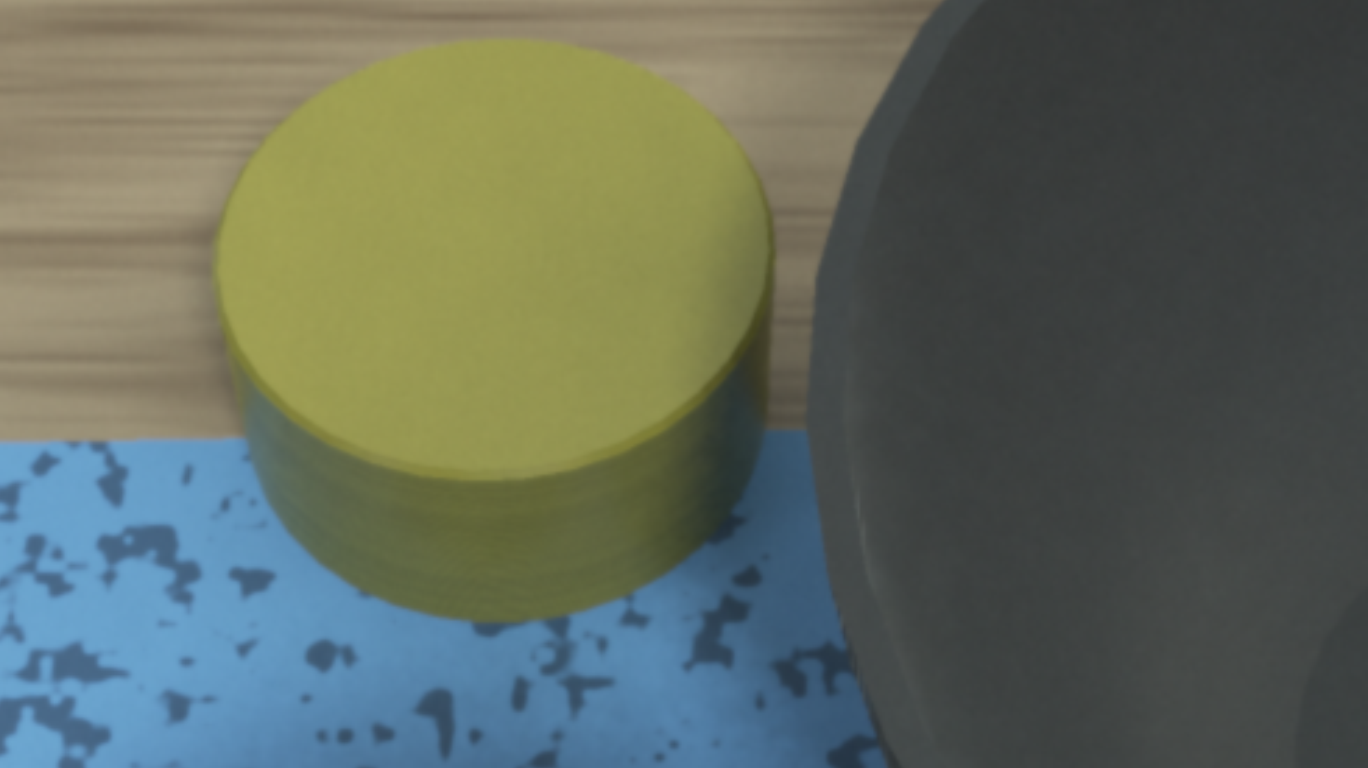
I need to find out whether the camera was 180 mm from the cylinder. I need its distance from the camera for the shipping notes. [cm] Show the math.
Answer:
True size ≈ 5.5 cm
Opposite edges: (221, 330), (771, 330)
Apparent size = 771 − 221 = 550 px
Focal length ≈ 2750 px
Distance from the camera = focal length × true size / apparent size = 2750 × 5.5 / 550 = 27.5 cm
